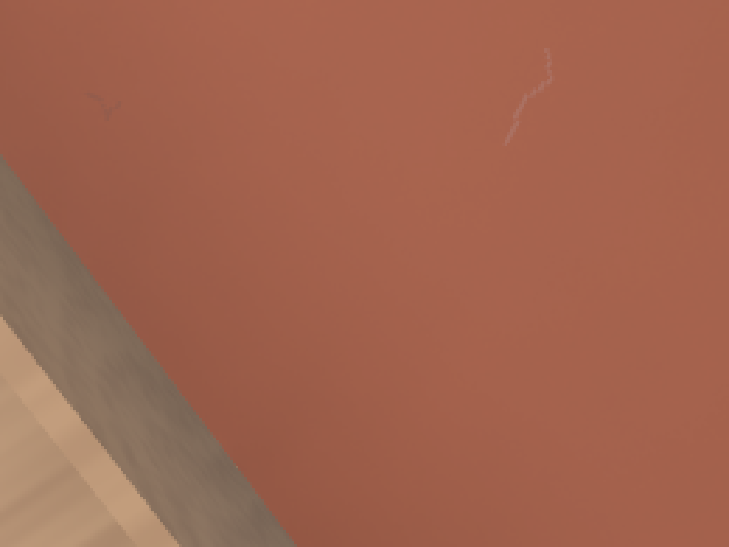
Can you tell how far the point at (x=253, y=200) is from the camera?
around 19.8 cm
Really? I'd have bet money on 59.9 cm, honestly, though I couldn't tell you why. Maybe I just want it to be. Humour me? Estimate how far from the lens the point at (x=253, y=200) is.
around 19.8 cm
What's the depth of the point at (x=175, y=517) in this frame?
around 15.8 cm
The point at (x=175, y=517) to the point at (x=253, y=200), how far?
around 5.2 cm
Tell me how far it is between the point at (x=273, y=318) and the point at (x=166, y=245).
around 1.7 cm
